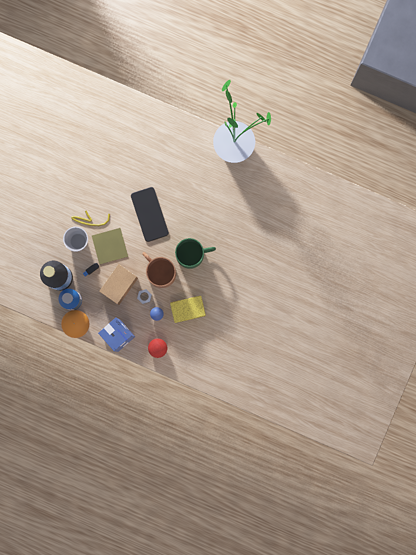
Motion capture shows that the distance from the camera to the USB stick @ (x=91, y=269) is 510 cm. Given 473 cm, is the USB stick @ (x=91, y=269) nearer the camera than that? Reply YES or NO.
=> NO
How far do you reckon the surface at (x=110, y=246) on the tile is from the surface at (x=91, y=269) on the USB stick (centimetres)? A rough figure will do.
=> 10 cm
